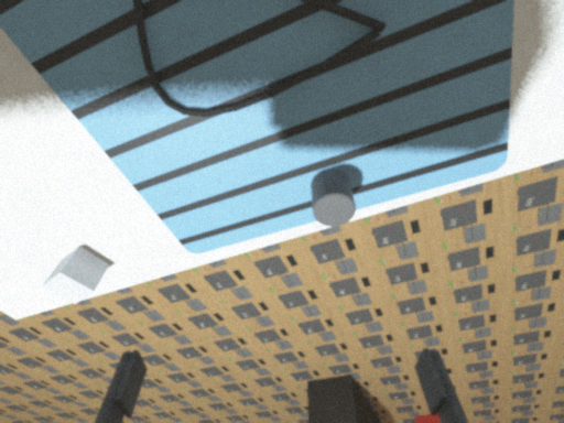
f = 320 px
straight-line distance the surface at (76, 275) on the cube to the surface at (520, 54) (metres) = 0.37
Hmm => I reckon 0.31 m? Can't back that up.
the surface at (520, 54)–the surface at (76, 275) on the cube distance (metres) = 0.37
